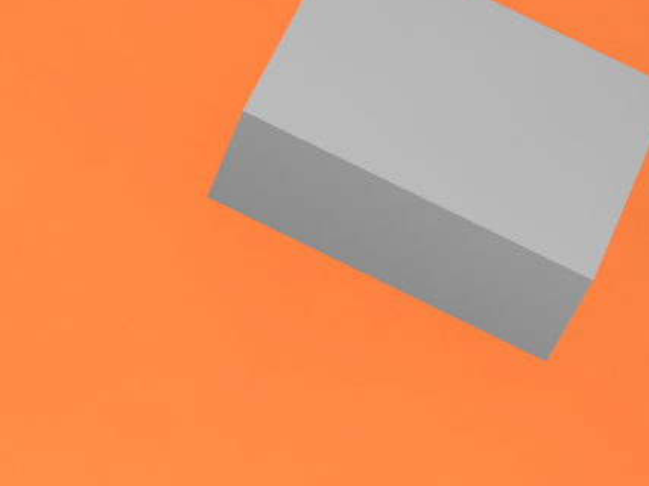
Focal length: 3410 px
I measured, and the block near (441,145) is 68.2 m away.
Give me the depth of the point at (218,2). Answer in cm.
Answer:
About 72.8 centimeters
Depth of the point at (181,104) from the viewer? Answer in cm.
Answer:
About 70.9 centimeters
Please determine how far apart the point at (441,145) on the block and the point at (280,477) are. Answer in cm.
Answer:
About 7.5 centimeters
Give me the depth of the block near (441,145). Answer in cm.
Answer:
About 68.2 centimeters, going by the photo. Is 68.2 m a typo?
